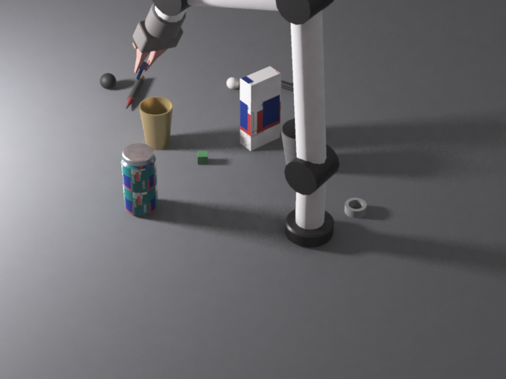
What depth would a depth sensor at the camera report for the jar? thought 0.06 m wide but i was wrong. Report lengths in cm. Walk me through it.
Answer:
Actual size ≈ 7.1 cm
Edge pixels: (123, 180), (156, 178)
Size in pixels = √((156 − 123)² + (180 − 178)²) = 33 px
Focal length ≈ 1270 px
Depth = focal length × actual size ÷ size in pixels = 1270 × 7.1 ÷ 33 = 273.2 cm
